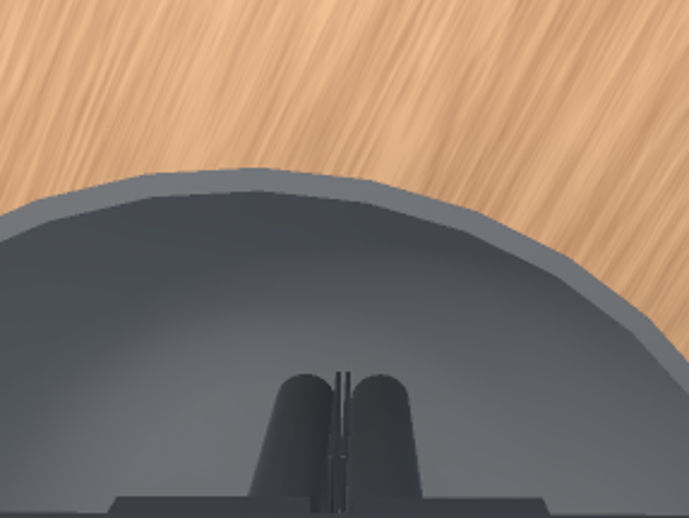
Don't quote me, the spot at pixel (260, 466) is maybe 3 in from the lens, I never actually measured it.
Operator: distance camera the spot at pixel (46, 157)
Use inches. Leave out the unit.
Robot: 5.1
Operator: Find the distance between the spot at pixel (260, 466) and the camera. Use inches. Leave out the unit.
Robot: 3.5
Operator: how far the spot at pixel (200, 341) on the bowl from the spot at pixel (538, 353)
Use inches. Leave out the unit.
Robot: 2.4
